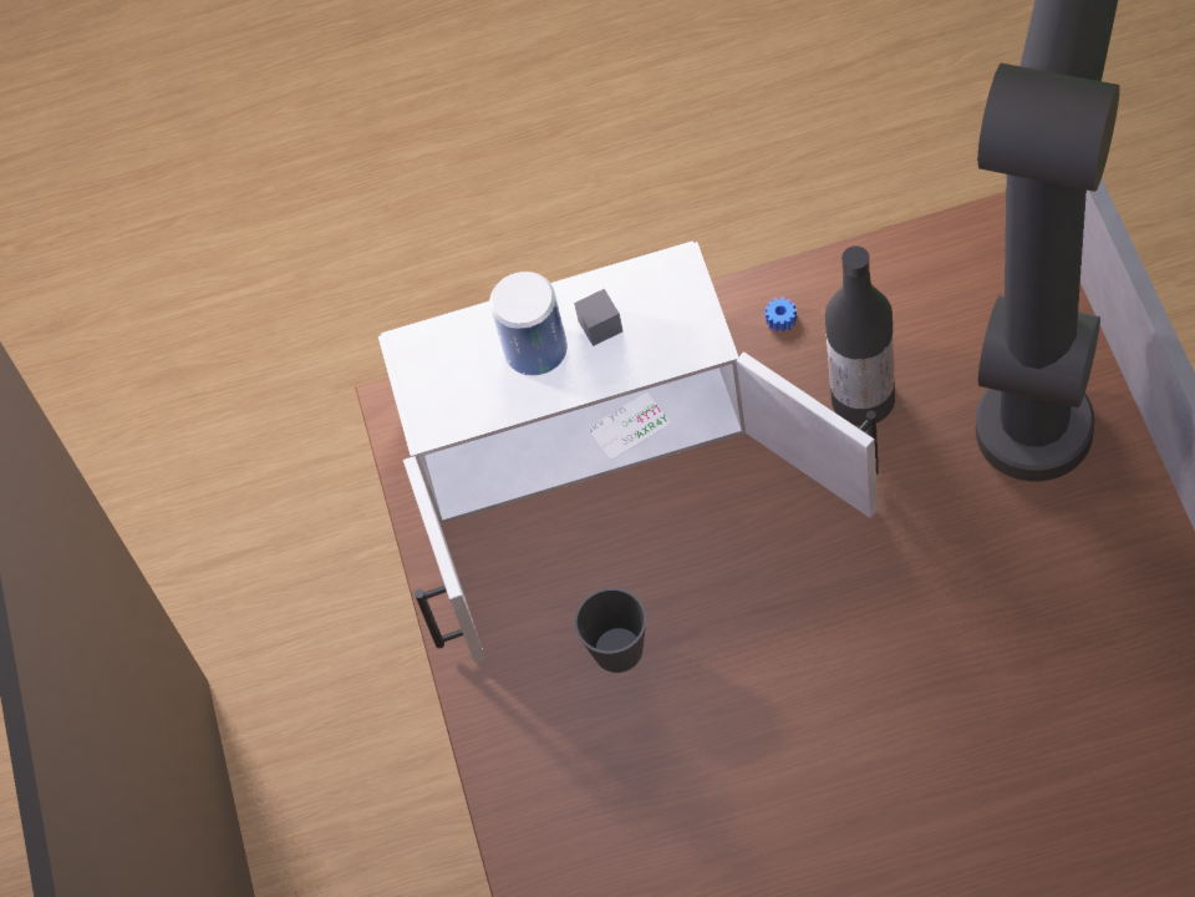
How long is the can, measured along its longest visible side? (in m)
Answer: 0.12 m
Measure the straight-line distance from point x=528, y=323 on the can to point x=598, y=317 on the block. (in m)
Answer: 0.11 m
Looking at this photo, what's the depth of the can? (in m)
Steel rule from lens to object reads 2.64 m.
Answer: 2.64 m
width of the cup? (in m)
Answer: 0.08 m
